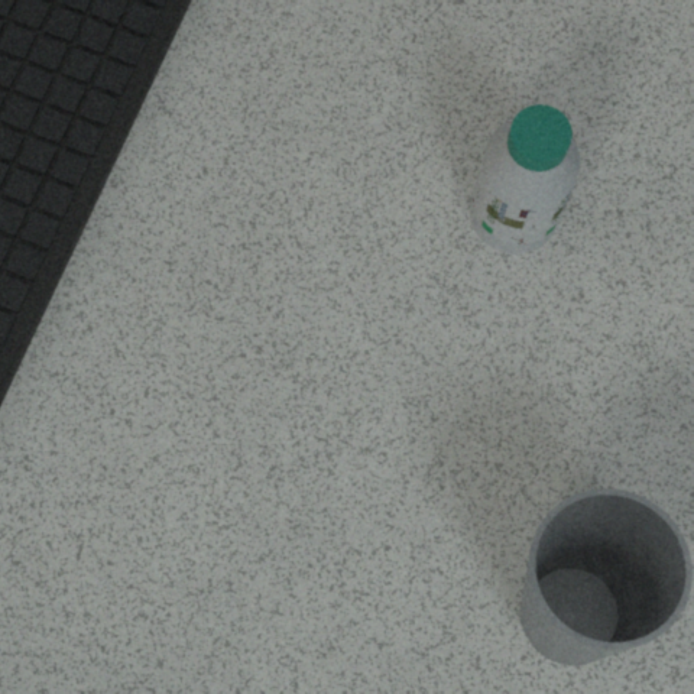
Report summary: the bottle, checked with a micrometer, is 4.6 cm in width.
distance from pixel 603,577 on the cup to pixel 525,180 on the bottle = 20.2 cm
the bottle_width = 4.6 cm
